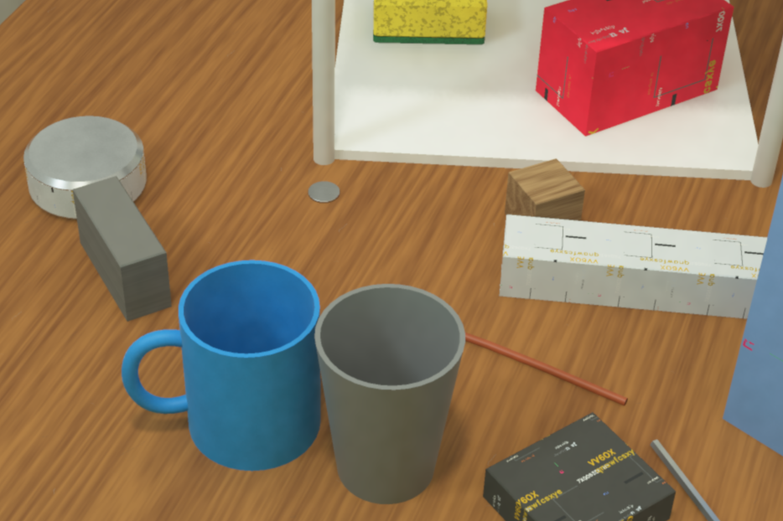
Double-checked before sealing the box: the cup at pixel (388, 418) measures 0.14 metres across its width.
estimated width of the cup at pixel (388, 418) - 0.14 metres.
